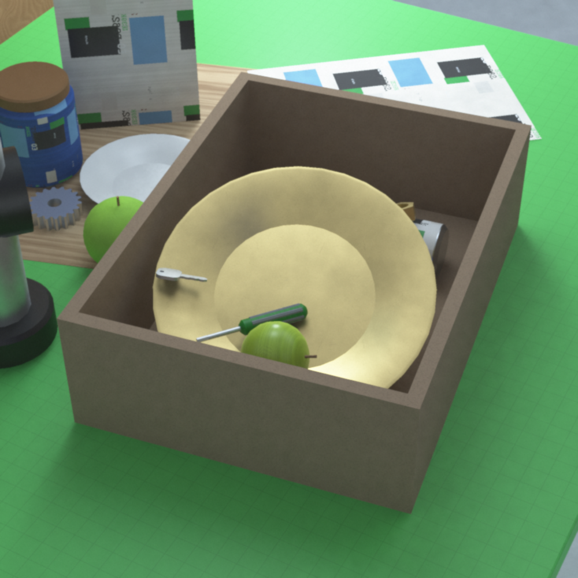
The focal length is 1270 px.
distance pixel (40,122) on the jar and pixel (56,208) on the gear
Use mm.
The distance is about 89mm.
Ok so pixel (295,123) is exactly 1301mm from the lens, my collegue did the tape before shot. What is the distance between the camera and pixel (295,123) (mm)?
1301mm, going by the figure you gave.
